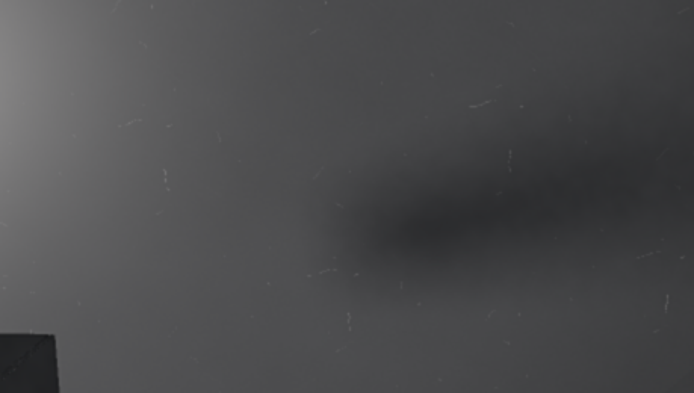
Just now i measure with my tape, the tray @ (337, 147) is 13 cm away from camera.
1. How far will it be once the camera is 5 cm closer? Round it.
8 cm
